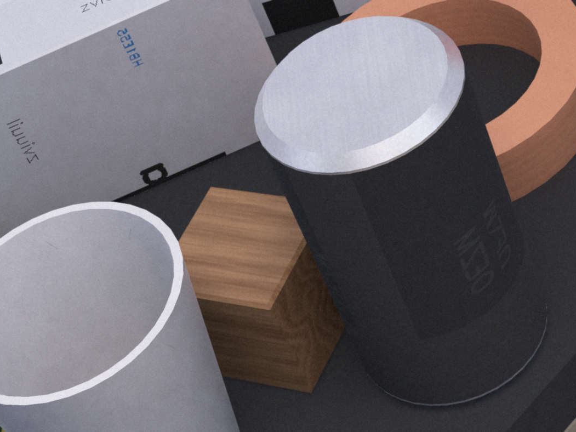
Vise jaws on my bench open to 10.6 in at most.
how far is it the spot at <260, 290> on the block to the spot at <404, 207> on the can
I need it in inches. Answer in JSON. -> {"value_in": 3.3}
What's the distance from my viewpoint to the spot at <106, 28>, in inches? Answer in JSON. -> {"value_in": 28.2}
